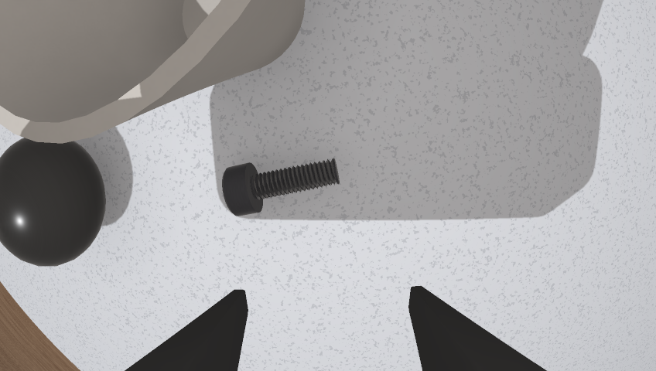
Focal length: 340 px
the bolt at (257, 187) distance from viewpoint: 12 cm
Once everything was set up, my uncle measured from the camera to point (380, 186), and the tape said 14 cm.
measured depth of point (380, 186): 14 cm
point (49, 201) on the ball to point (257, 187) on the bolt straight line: 8 cm
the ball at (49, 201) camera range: 10 cm
